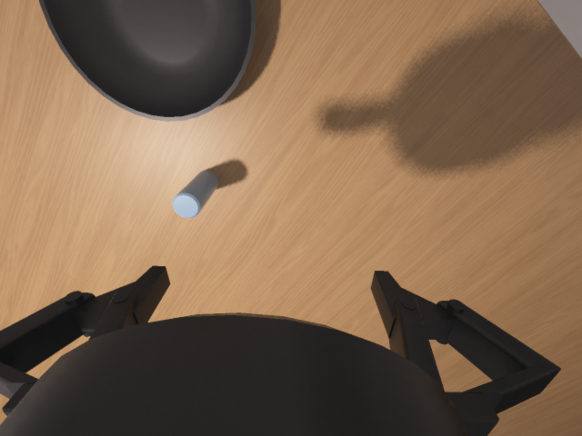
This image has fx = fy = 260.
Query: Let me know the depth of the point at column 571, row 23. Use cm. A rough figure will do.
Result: The camera is 90 centimeters from the point at column 571, row 23.
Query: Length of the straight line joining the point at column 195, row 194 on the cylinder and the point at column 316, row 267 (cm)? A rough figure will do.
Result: The distance is about 16 centimeters.
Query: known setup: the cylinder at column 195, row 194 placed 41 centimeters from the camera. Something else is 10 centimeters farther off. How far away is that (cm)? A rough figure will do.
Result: It works out to 51 centimeters.
